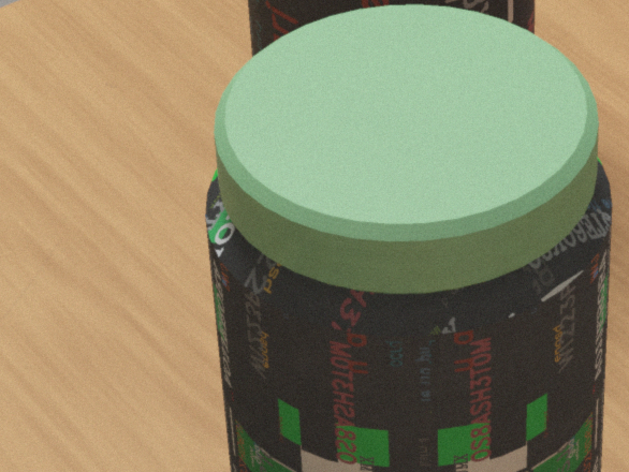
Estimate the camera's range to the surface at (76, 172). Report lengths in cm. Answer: Somewhere near 58.2 cm.
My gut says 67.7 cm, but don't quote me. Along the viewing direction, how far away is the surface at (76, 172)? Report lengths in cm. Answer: Around 58.2 cm.
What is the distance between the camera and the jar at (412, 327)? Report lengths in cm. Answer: It's roughly 39.5 cm from the lens.
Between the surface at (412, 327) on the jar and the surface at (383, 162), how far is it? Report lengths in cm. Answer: Around 2.8 cm.
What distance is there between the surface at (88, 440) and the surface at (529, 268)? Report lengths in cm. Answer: It's about 14.4 cm.
